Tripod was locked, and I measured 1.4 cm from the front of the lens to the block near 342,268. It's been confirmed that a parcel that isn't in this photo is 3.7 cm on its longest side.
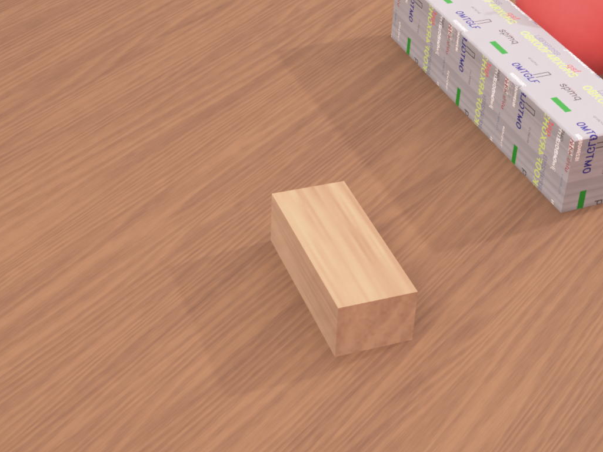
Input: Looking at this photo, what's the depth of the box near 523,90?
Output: Approximately 57.8 cm.
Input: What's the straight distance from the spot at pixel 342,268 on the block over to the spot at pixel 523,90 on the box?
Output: Approximately 14.8 cm.
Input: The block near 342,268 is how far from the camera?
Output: 1.4 cm can't be right. It looks like about 49 cm.
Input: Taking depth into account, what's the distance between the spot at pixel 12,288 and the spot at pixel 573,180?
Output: Approximately 25.1 cm.
